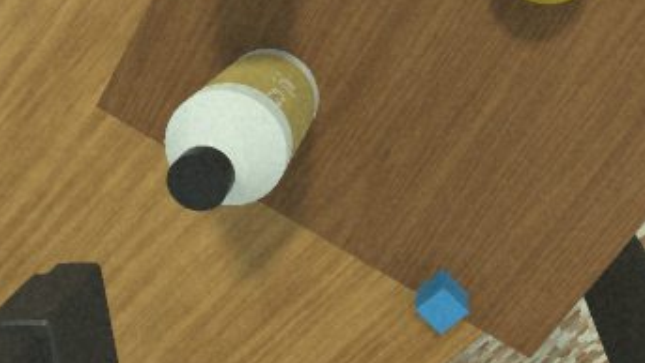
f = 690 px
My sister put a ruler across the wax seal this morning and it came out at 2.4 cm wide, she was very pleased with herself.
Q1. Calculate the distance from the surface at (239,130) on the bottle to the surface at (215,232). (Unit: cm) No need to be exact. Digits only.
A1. 19

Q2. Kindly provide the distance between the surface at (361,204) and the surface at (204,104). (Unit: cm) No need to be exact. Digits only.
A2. 18

